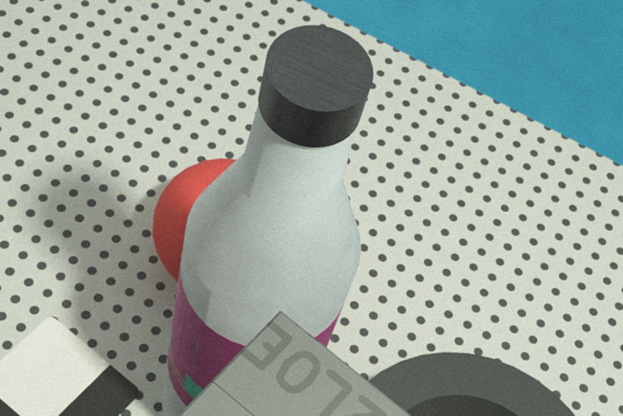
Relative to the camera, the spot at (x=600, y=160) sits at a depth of 626 mm.
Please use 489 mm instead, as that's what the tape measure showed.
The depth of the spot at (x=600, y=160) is 489 mm.
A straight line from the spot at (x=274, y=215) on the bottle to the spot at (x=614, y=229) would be 226 mm long.
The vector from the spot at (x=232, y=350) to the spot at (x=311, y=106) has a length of 97 mm.
